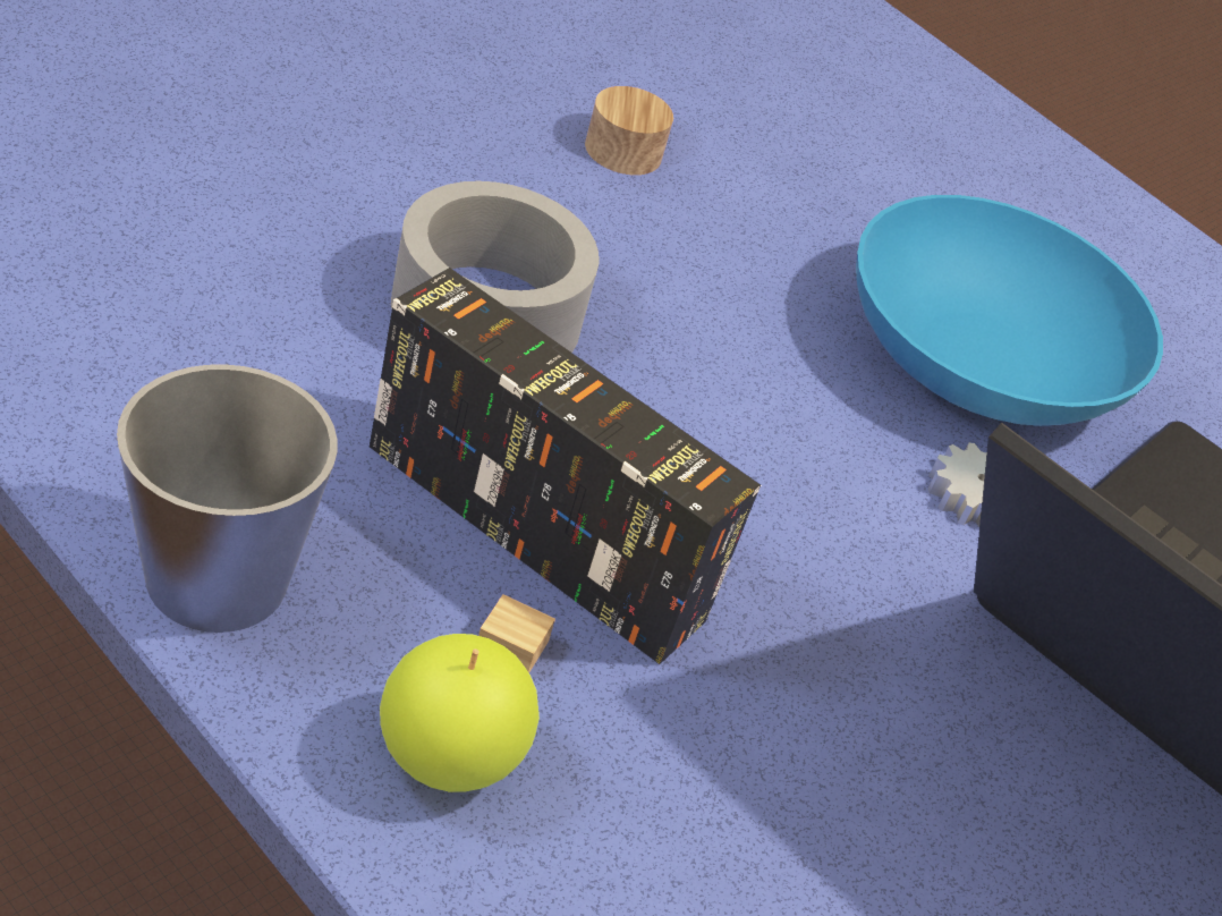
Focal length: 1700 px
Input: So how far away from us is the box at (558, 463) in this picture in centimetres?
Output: 73.3 centimeters
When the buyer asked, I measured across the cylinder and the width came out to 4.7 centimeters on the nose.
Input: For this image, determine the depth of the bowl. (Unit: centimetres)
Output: 101.2 centimeters
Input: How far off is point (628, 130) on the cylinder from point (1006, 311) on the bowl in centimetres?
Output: 24.8 centimeters
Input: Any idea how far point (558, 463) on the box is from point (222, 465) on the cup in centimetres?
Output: 14.4 centimeters
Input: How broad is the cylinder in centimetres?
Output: 4.7 centimeters
